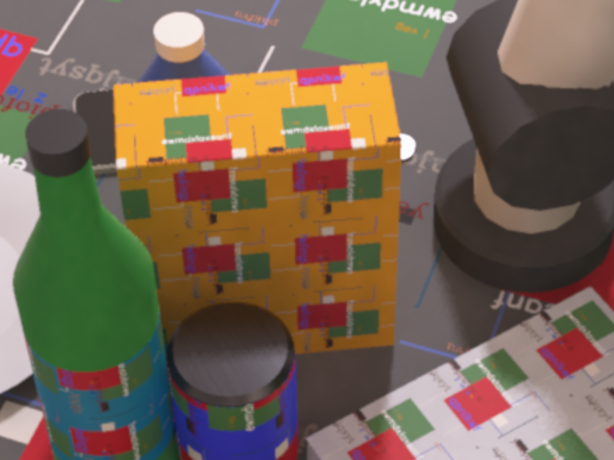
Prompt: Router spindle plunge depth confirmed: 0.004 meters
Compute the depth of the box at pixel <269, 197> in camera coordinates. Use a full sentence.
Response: Along the camera's viewing axis, the box at pixel <269, 197> is 1.001 meters out.

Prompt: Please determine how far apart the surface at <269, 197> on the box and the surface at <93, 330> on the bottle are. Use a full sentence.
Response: In the real scene, the surface at <269, 197> on the box and the surface at <93, 330> on the bottle are separated by 0.148 meters, point to point.

